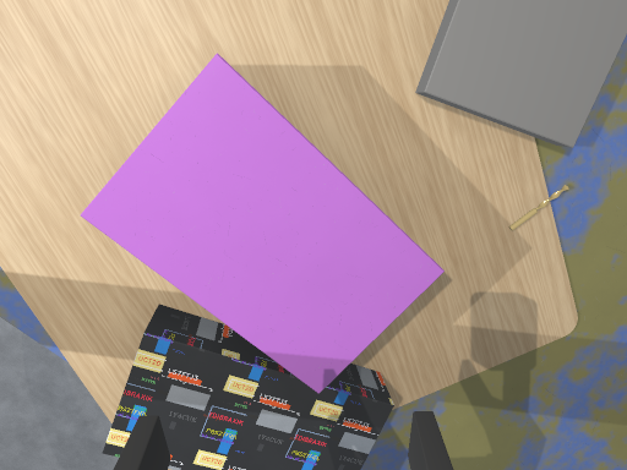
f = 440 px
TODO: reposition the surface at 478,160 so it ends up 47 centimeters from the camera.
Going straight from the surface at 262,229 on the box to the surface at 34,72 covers 20 centimeters.
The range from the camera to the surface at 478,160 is 35 centimeters.
